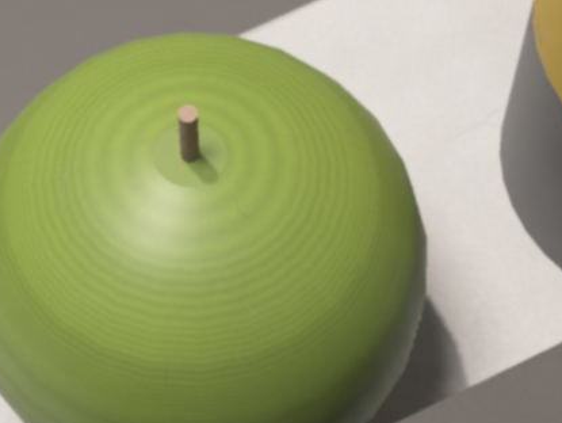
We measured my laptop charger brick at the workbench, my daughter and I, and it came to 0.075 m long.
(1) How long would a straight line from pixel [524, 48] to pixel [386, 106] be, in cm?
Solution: 3.7 centimetres
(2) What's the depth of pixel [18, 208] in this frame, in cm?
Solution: 21.9 centimetres
